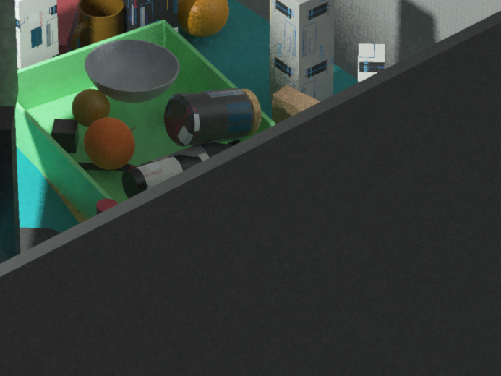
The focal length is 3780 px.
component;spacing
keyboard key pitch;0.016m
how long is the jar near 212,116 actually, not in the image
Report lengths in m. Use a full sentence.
The span of the jar near 212,116 along its longest direction is 0.14m.
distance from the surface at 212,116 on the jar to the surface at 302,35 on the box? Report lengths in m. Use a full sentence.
The Euclidean distance from the surface at 212,116 on the jar to the surface at 302,35 on the box measures 0.21m.
